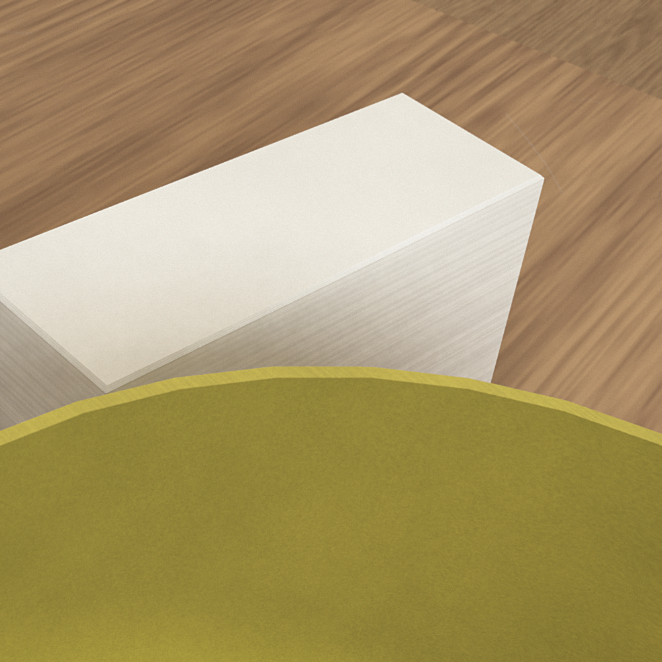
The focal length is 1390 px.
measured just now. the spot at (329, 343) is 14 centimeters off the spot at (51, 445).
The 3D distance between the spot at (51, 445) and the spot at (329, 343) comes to 14 centimeters.
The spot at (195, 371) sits 34 centimeters from the camera.
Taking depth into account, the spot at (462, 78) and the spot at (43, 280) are 35 centimeters apart.
